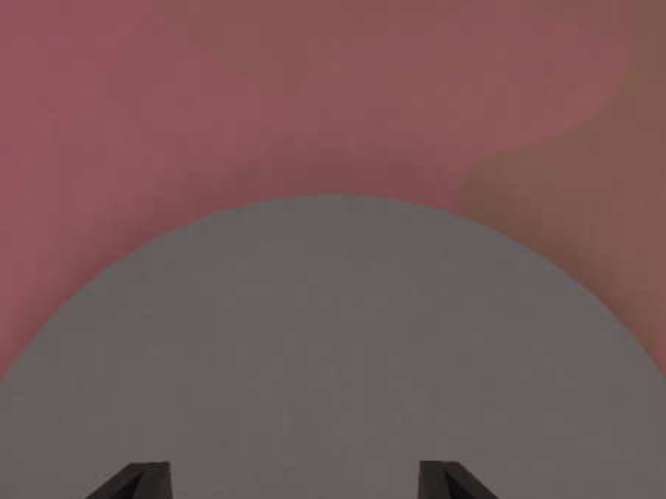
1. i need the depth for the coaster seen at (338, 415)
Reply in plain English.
Approximately 4.5 inches.
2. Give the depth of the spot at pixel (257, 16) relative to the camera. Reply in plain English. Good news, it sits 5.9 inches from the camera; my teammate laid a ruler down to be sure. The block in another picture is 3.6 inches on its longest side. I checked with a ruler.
That's 5.9 inches.
